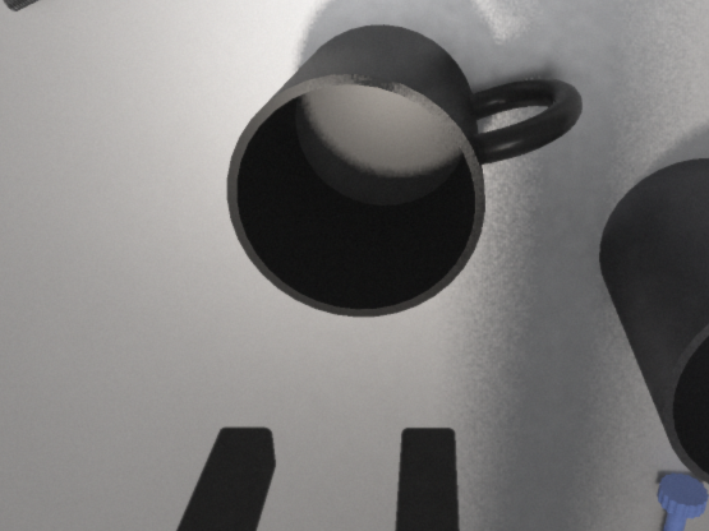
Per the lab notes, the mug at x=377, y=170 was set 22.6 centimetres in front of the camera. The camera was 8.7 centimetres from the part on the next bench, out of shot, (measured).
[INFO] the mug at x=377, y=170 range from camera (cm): 22.6
